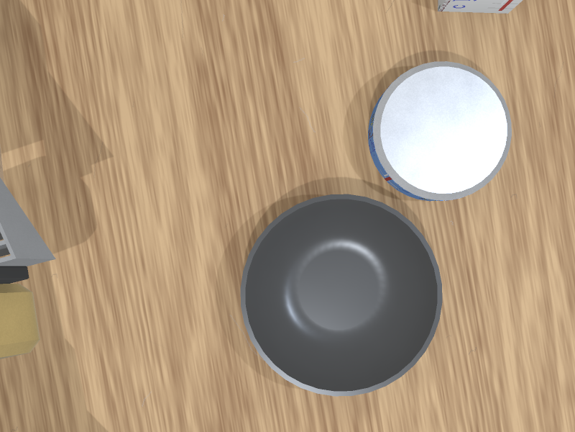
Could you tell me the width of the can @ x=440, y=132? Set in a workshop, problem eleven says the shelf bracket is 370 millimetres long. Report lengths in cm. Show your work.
Depth: about 42.9 cm
Edges: (368, 131), (511, 131)
Apparent span = 511 - 368 = 143 px
Focal length: about 700 px
Real span = depth * apparent span / focal length = 42.9 * 143 / 700 = 8.8 cm
